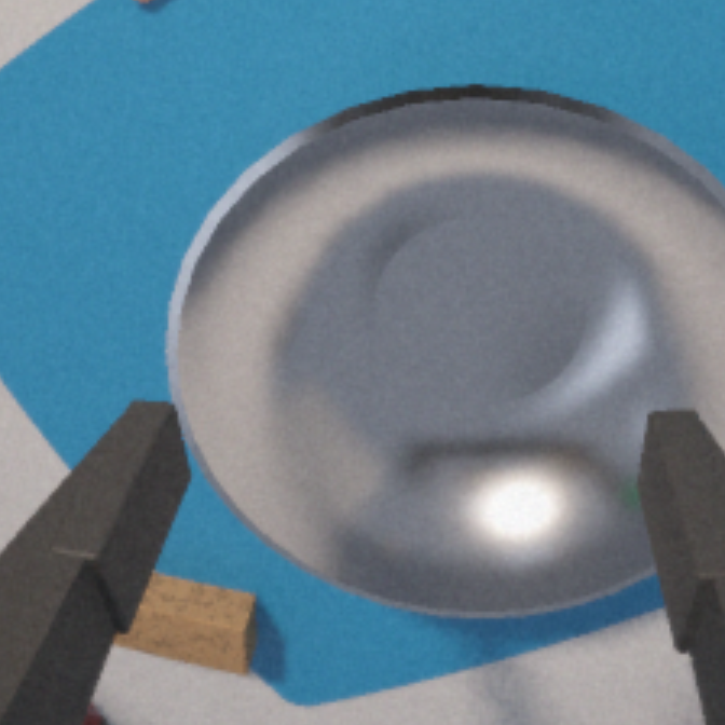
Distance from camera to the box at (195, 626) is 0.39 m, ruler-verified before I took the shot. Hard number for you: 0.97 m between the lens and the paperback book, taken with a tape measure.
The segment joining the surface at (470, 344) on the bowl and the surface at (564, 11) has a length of 0.128 m.
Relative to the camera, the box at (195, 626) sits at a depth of 0.39 m.
